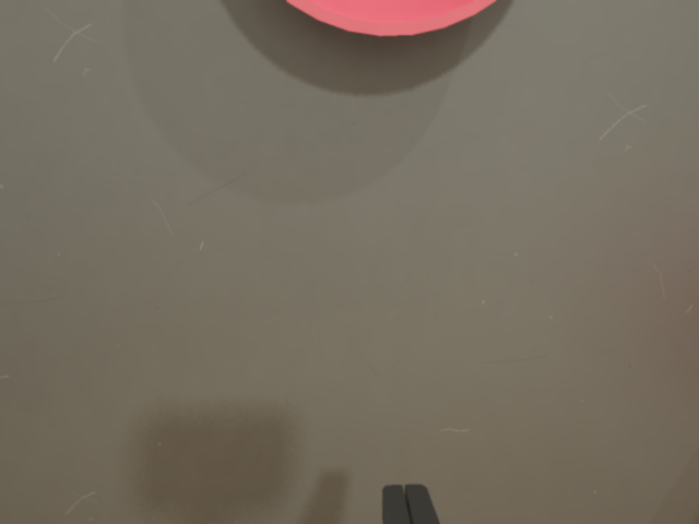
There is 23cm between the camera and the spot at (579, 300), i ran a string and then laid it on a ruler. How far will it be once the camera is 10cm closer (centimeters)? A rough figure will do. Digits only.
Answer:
13
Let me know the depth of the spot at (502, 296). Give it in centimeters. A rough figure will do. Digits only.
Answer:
23
